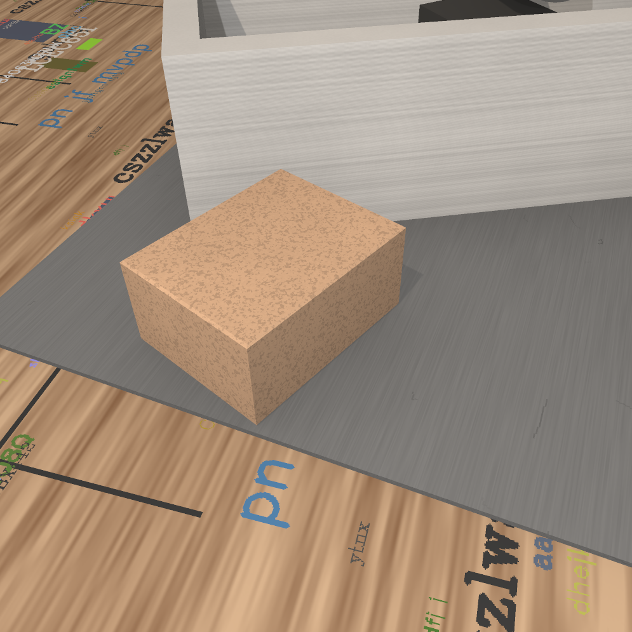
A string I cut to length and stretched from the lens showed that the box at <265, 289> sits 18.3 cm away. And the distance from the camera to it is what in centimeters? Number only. 18.3
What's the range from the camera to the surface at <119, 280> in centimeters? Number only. 23.9
